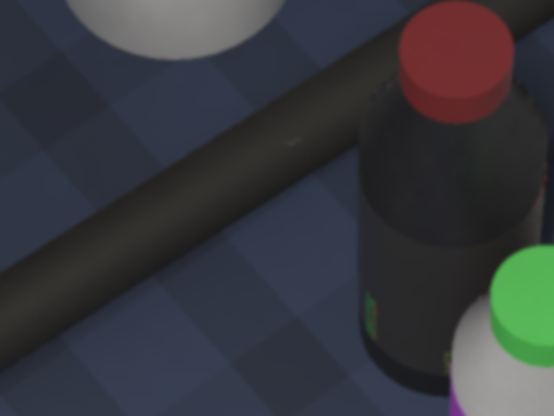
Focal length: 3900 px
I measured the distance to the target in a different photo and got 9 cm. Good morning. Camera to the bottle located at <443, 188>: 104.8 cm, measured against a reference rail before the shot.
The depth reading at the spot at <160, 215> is 115.2 cm.
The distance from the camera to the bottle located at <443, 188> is 104.8 cm.
